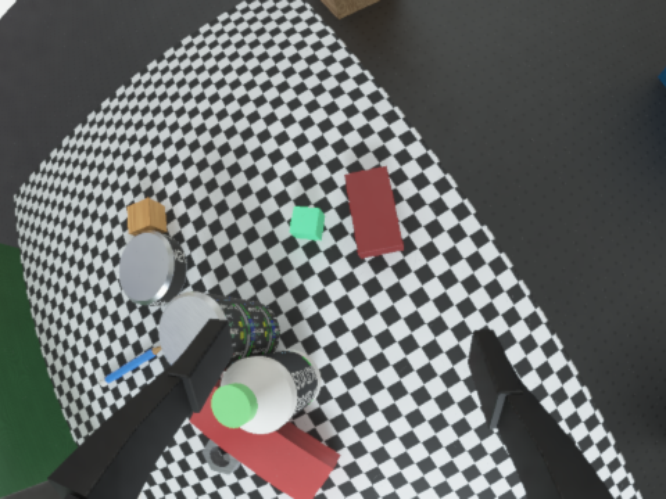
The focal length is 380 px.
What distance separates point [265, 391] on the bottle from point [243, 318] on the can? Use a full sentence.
The 3D distance between point [265, 391] on the bottle and point [243, 318] on the can comes to 7 centimeters.

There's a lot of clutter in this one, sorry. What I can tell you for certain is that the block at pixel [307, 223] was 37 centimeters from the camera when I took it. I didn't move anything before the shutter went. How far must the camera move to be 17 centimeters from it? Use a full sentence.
Going by the figure you gave, it's 20 centimeters.

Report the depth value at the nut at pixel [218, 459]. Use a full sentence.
The nut at pixel [218, 459] has a depth from the camera of 36 centimeters.

